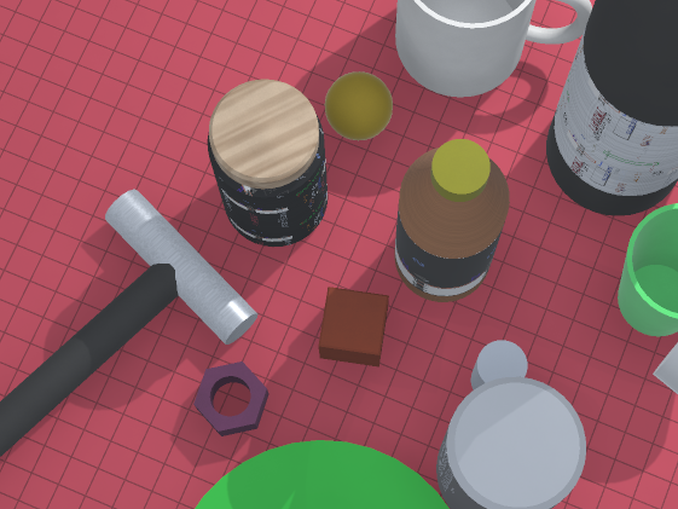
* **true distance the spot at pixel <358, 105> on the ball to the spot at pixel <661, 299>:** 22.2 centimetres.
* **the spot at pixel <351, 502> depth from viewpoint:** 83.5 centimetres.
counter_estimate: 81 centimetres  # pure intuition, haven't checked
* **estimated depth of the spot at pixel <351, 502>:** 83.5 centimetres.
